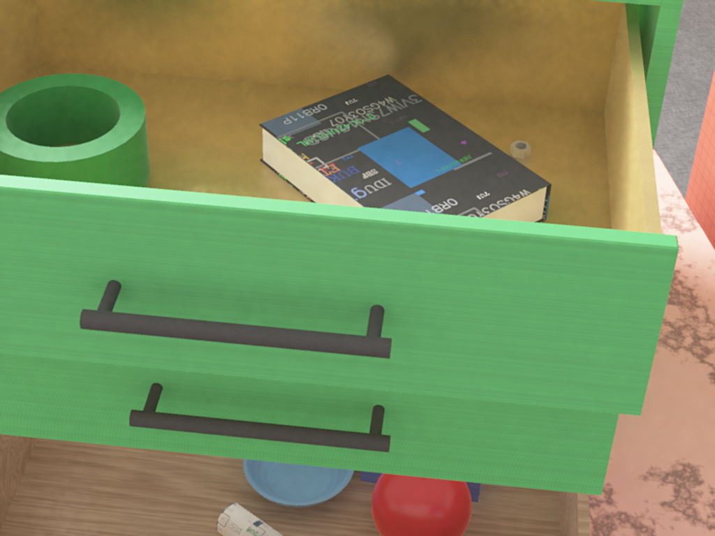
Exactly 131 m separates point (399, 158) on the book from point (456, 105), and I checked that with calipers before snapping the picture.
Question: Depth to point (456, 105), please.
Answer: 1010 mm

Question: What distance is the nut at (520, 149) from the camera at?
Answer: 953 mm

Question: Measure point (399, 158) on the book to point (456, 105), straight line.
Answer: That 131 m doesn't fit this picture. I'd estimate 131 mm.

